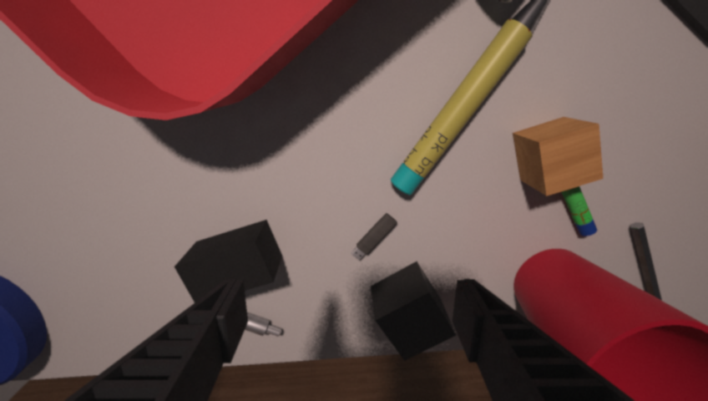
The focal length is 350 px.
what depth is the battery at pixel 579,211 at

0.225 m

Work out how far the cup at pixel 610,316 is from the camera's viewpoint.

0.17 m

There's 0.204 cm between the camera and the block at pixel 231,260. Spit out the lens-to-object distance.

0.204 cm can't be right. It looks like about 0.204 m.

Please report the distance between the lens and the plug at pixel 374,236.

0.23 m

